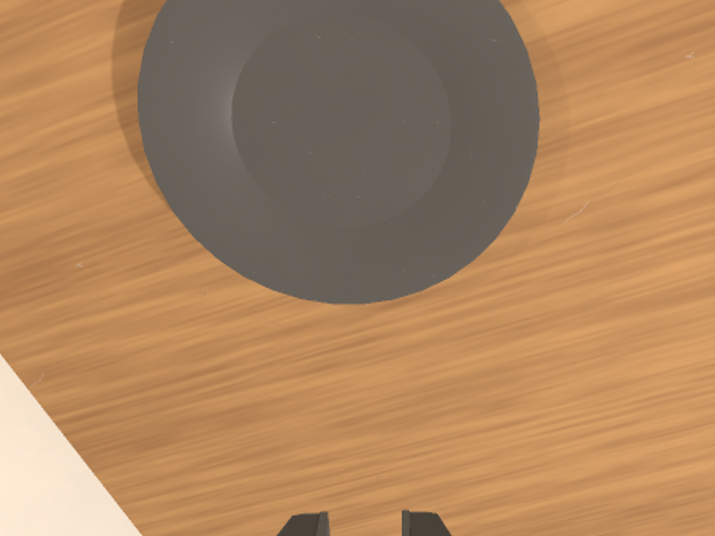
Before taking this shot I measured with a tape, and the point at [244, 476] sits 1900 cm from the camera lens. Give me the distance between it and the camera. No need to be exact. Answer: Roughly 46 cm. The 1900 cm figure must have the wrong number or unit.
